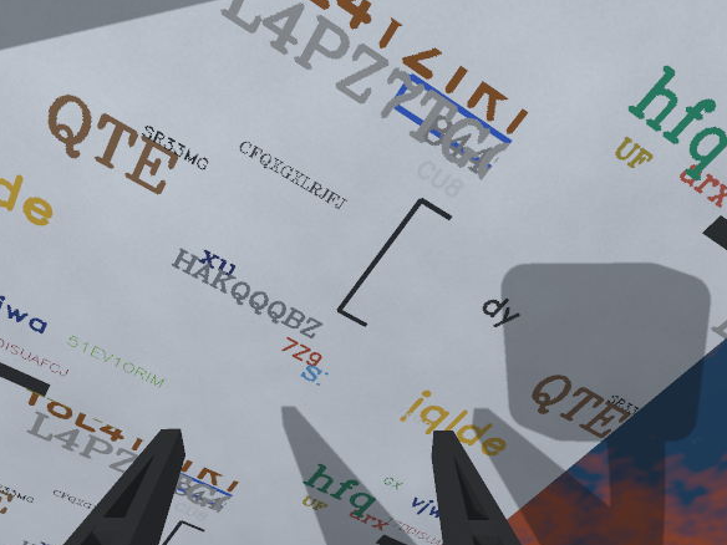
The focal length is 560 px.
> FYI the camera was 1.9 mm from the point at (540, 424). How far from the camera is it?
About 175 mm, going by the photo. Is 1.9 mm a typo?
